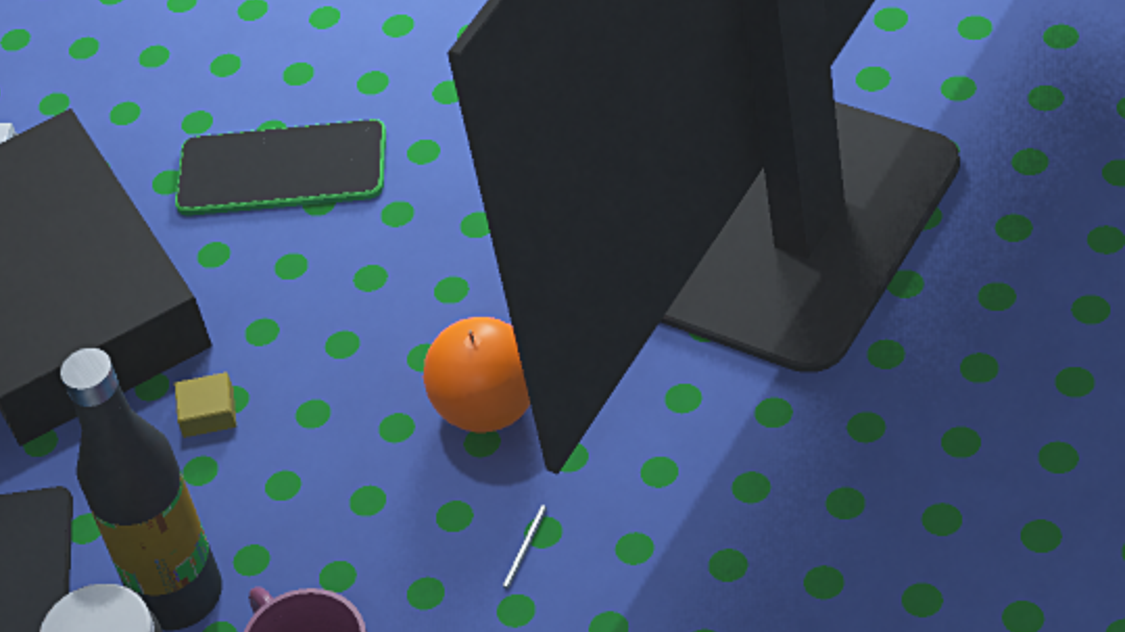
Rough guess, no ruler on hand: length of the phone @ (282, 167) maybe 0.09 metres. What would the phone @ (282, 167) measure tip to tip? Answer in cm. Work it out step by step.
Distance ≈ 207.6 cm
Edge pixels: (177, 177), (385, 157)
Span in the image = √((385 − 177)² + (177 − 157)²) = 209 px
Focal length ≈ 2880 px
Physical span = distance × span in the image / focal length = 207.6 × 209 / 2880 = 15.1 cm
